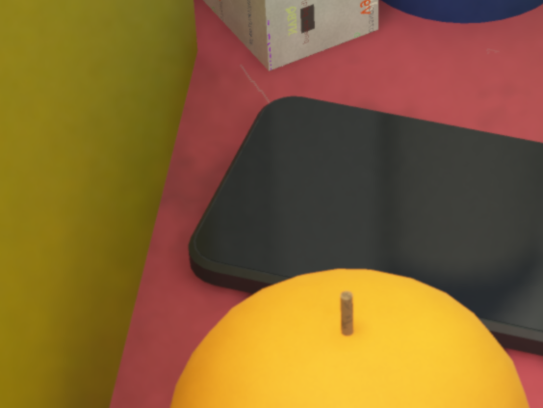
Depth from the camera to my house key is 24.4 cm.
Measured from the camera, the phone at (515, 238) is 51.5 cm away.
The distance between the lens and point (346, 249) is 51.5 cm.
